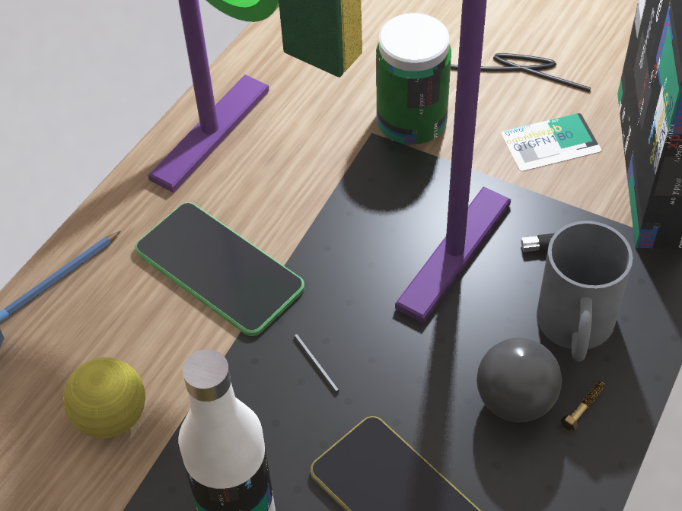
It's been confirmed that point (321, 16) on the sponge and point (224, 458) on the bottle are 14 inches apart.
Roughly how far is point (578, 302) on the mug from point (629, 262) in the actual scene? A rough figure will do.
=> 2 inches
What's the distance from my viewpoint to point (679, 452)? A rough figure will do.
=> The depth is 82 inches.
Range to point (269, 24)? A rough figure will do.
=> The depth is 54 inches.
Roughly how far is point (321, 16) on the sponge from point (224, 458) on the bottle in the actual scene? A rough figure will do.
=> That's given as 14 inches.
